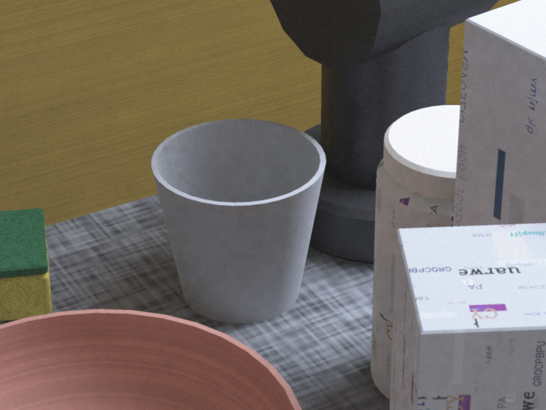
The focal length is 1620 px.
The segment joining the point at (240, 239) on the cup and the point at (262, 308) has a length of 5.3 centimeters.
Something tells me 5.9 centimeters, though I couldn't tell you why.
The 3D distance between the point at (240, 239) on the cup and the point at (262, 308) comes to 5.3 centimeters.
